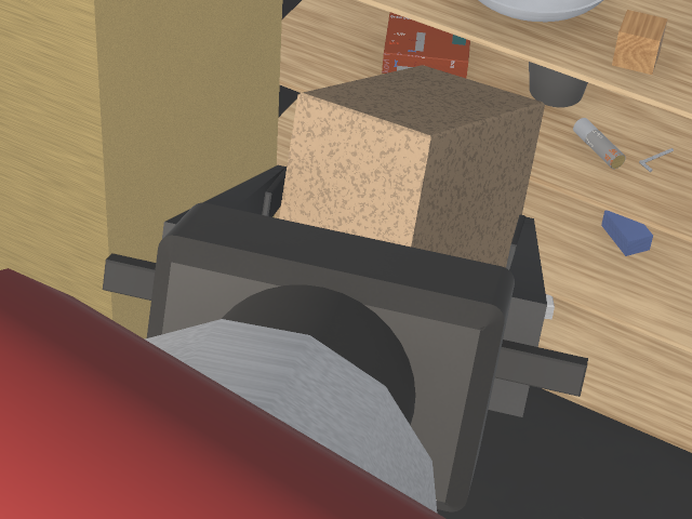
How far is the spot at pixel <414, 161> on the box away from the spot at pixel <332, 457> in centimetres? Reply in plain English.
~23.2 cm
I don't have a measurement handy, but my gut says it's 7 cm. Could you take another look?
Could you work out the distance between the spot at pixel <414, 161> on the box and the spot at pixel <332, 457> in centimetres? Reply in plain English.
The distance is about 23.2 cm.
